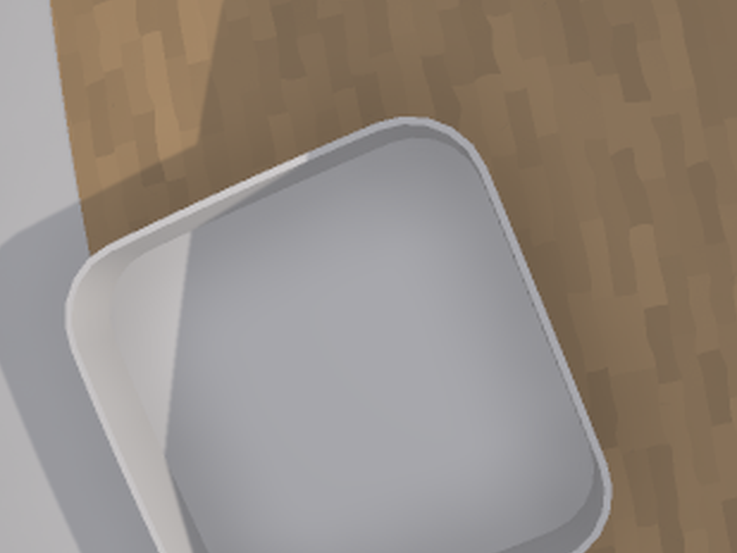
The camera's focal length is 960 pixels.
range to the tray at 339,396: 35 cm
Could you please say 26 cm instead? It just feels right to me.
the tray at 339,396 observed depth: 35 cm
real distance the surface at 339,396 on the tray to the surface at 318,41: 13 cm
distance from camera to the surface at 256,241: 35 cm
